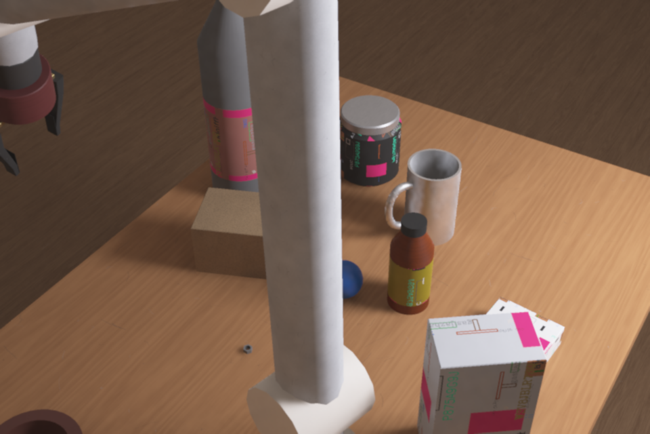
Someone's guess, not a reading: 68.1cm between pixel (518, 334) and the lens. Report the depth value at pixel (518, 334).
83cm or so.
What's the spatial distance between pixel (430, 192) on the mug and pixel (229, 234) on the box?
It's about 25.6cm.
